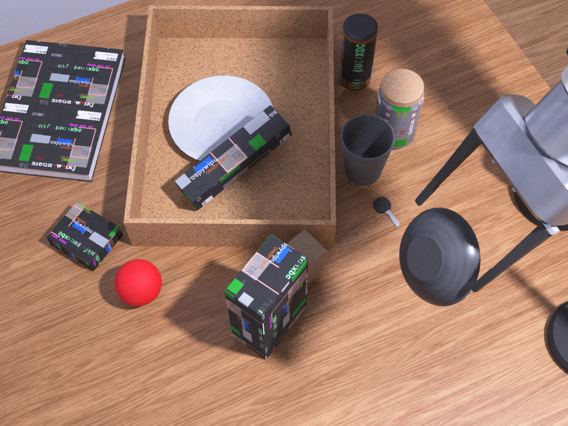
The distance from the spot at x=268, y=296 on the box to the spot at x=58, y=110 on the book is 21 in.
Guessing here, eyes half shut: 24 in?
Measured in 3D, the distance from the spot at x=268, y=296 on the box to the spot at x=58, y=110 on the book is 21 in.
